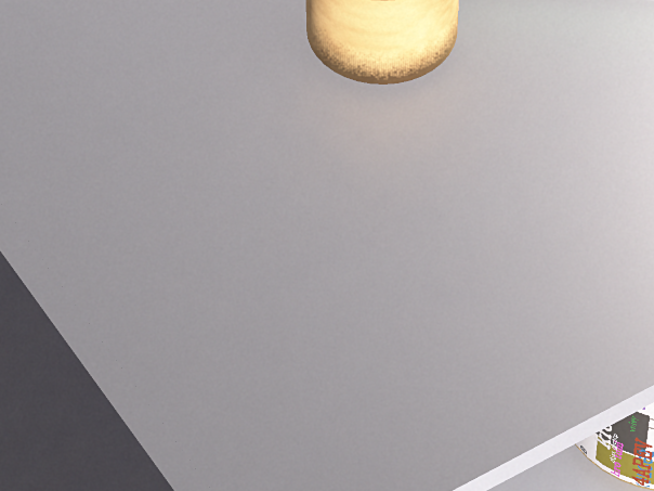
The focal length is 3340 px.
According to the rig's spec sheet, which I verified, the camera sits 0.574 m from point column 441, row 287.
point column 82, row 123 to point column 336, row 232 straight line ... 0.052 m
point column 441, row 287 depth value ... 0.574 m
